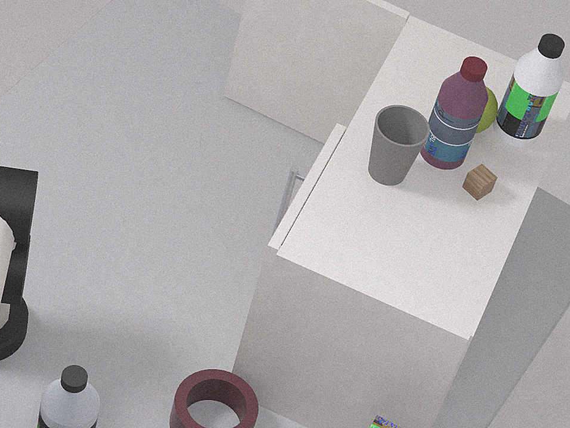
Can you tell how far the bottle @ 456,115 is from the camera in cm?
203 cm
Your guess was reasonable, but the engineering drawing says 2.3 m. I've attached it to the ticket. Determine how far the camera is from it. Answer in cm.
230 cm
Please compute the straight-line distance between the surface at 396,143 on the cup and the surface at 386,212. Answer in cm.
10 cm
